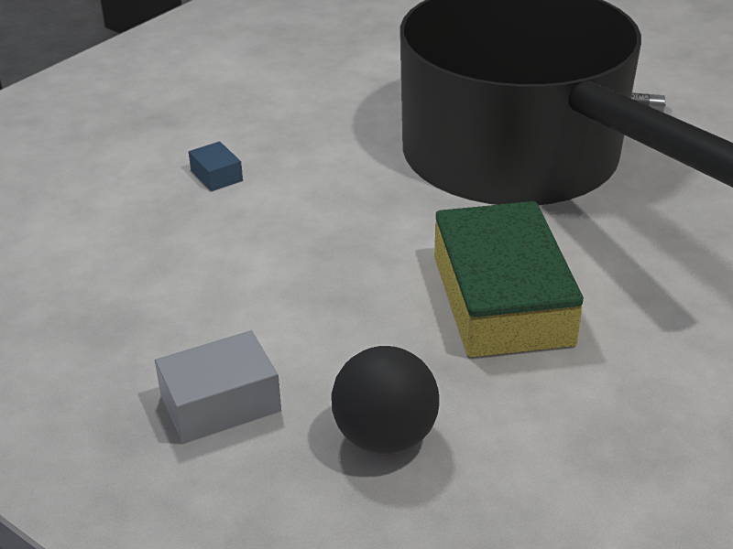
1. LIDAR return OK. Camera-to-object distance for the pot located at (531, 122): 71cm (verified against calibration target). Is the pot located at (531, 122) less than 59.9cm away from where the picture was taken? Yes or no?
no
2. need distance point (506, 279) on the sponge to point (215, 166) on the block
25cm
